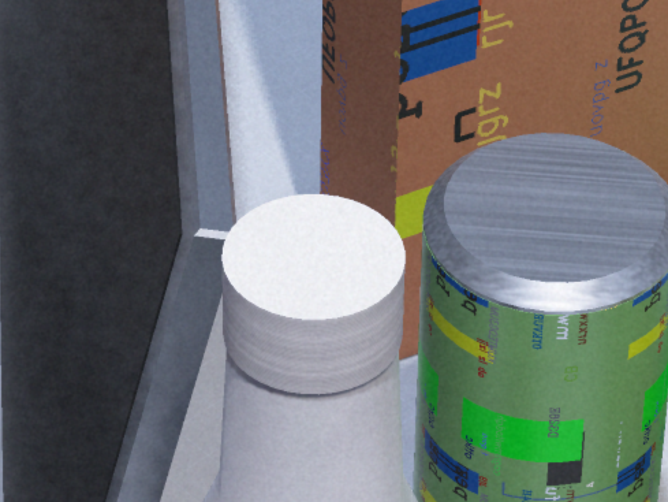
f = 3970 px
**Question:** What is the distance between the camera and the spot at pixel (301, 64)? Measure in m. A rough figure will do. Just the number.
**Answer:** 1.04

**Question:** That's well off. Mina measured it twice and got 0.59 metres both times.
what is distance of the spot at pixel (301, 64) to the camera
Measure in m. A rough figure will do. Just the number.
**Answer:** 0.59

